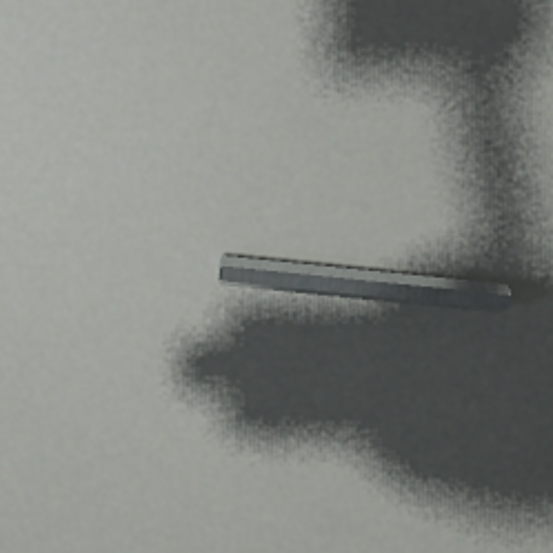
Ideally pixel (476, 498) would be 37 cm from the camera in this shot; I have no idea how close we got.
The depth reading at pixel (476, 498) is 29.2 cm.
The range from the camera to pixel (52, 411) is 27 cm.
